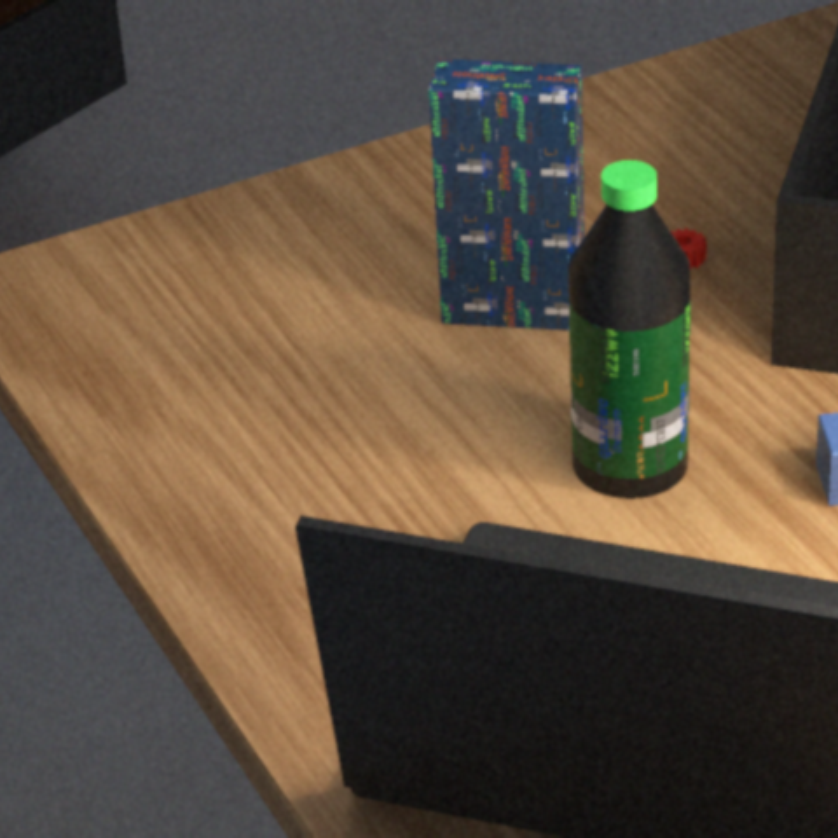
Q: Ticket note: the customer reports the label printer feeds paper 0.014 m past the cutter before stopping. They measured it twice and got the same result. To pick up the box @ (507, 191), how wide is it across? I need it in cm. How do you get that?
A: Distance ≈ 170.5 cm
Edge pixels: (435, 195), (581, 193)
Apparent size = √((581 − 435)² + (195 − 193)²) = 146 px
Focal length ≈ 2830 px
True size = distance × apparent size ÷ focal length = 170.5 × 146 ÷ 2830 = 8.8 cm
